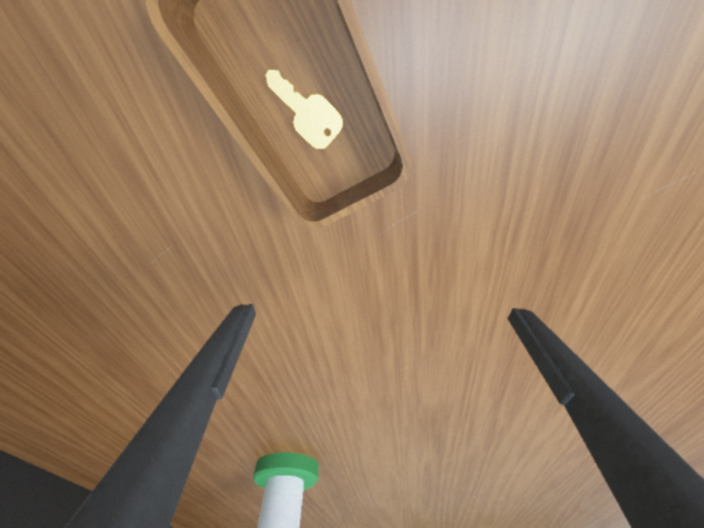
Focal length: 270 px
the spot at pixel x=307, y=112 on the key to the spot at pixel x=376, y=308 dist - 140 millimeters
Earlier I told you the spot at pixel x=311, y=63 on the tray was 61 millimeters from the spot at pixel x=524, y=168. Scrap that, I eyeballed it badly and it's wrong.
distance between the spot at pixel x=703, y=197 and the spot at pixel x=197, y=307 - 337 millimeters
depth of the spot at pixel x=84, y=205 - 155 millimeters
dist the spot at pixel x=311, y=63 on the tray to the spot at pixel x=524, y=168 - 122 millimeters
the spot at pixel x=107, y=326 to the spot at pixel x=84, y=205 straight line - 110 millimeters
